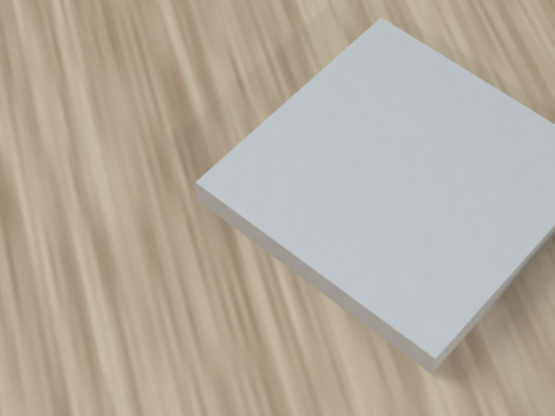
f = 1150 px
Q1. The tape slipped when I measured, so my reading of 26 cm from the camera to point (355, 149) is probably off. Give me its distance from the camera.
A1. ~31.3 cm

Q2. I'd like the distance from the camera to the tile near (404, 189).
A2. ~30.5 cm

